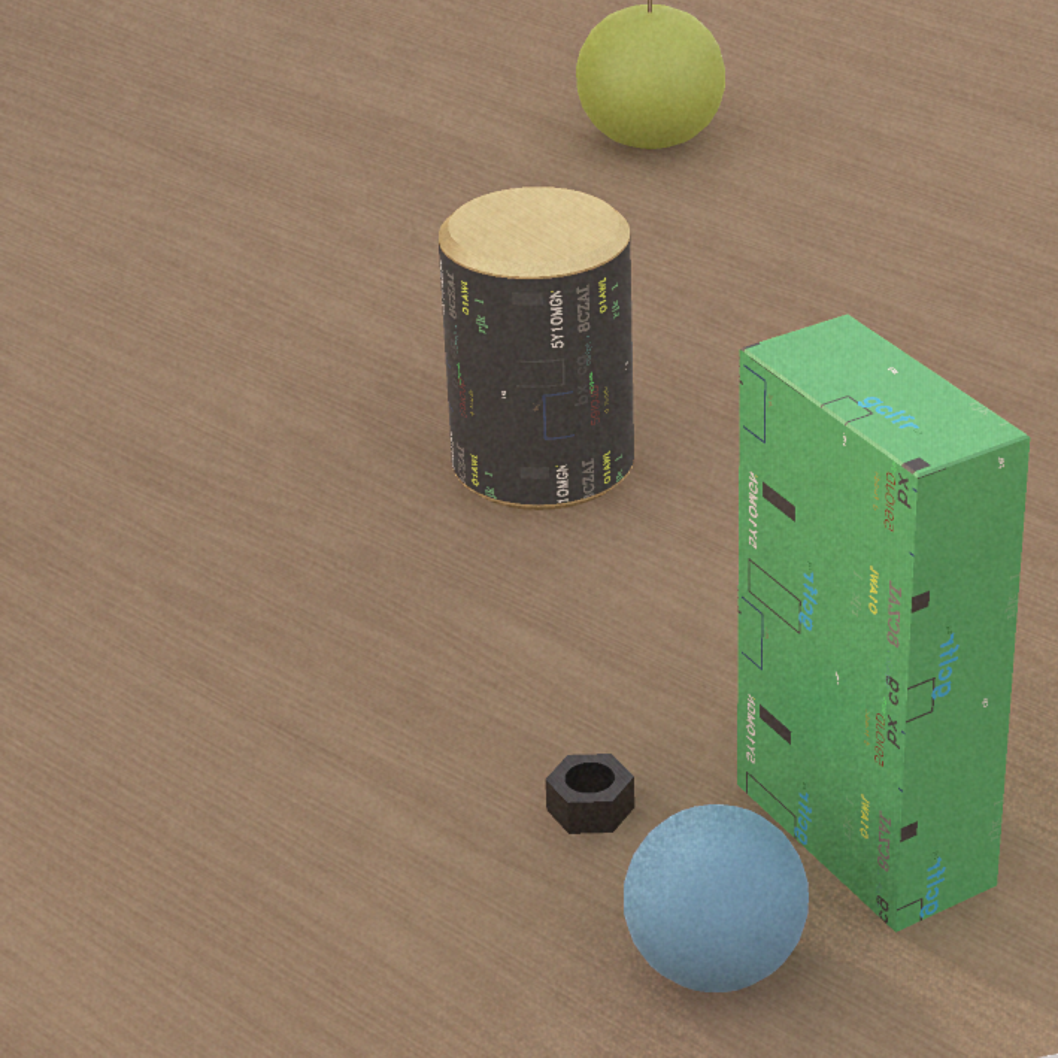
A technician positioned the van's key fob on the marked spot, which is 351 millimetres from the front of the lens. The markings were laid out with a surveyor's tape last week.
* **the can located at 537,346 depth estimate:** 1000 millimetres
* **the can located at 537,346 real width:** 72 millimetres
